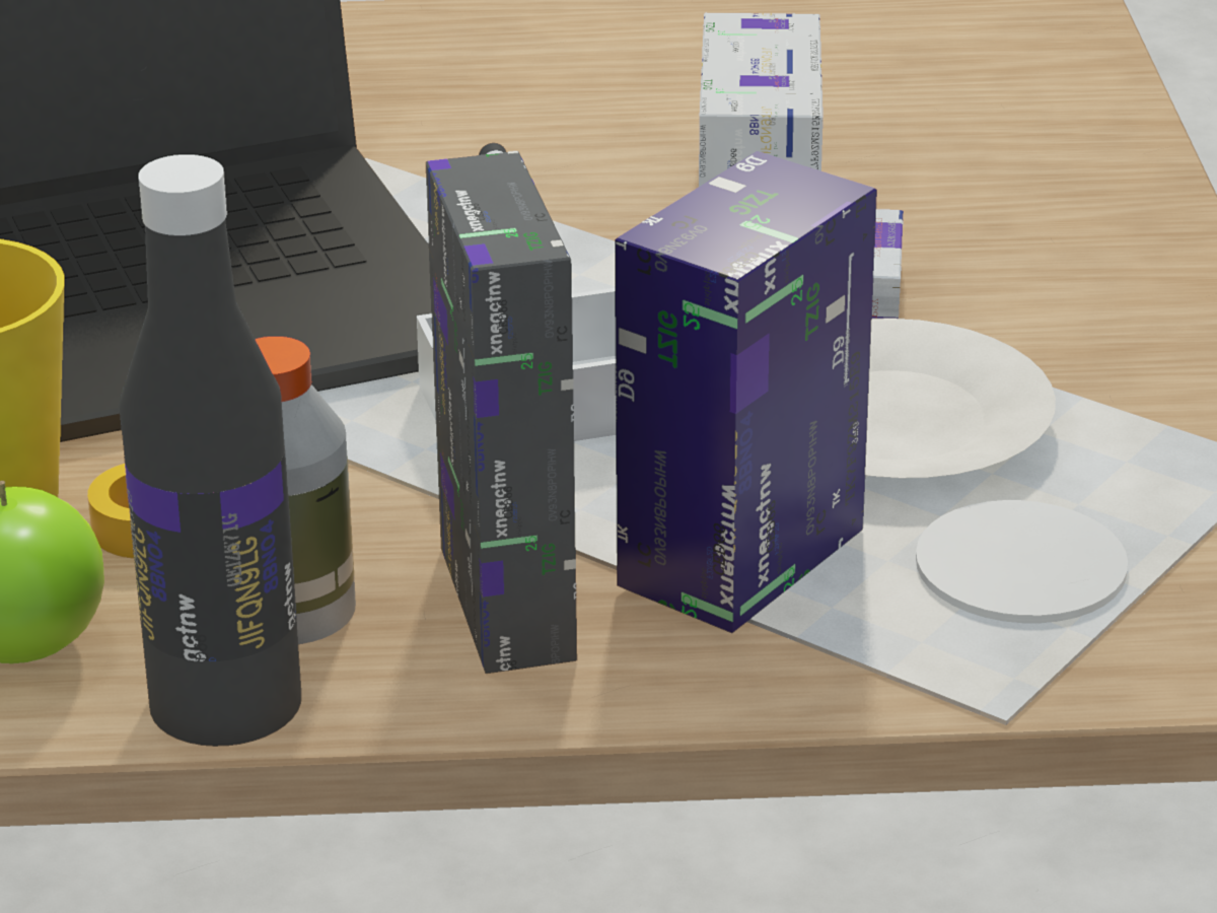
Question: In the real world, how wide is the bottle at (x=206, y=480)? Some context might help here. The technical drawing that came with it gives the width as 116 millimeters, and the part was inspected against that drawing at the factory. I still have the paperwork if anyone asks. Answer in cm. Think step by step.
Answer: True size: about 11.6 cm, as given
So the width is 11.6 cm.
